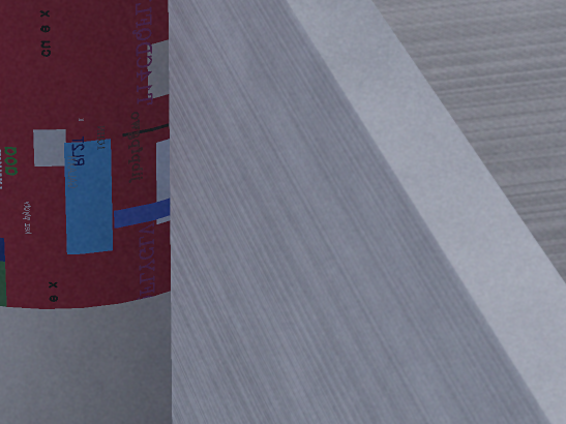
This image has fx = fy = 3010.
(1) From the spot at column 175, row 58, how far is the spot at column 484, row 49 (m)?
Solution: 0.054
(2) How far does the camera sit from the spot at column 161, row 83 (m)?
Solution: 0.594
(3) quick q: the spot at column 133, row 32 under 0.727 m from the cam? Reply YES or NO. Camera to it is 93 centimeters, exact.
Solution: NO
